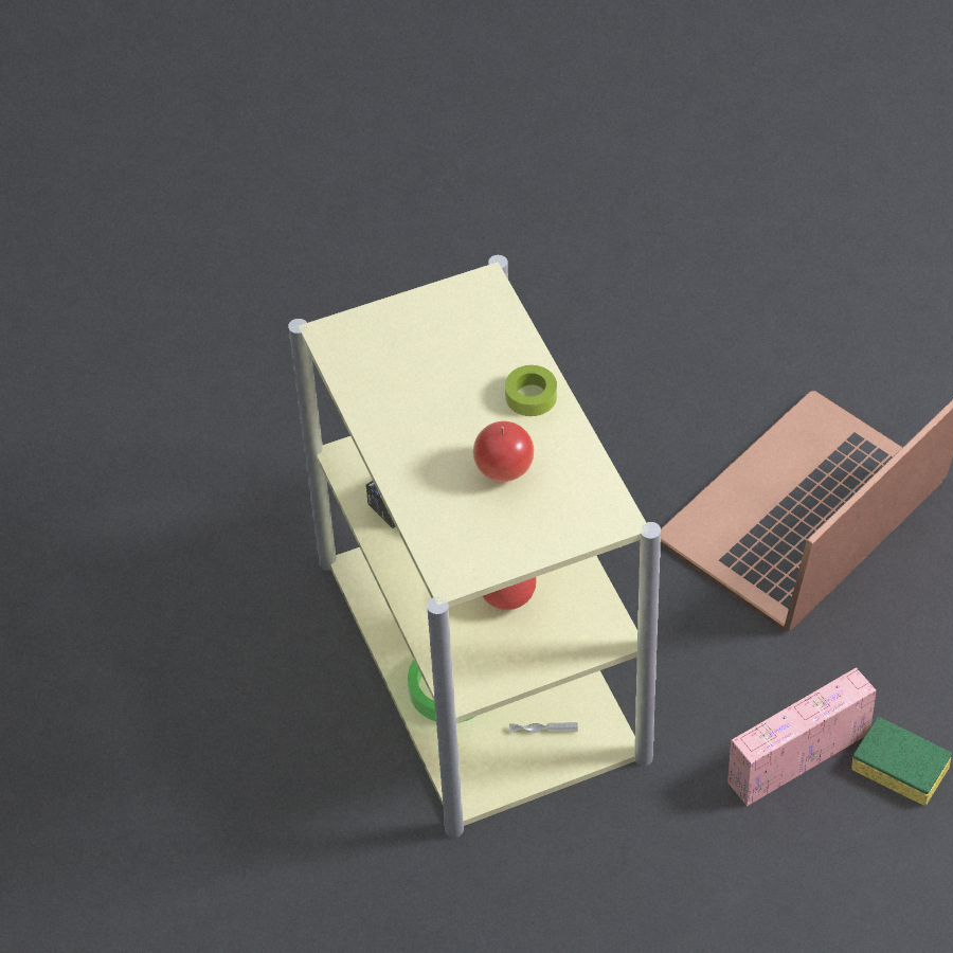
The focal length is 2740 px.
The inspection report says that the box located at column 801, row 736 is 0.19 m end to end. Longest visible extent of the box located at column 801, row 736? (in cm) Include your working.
Real size ≈ 19.0 cm (your figure)
There's nothing to calculate: the length is 19.0 cm.
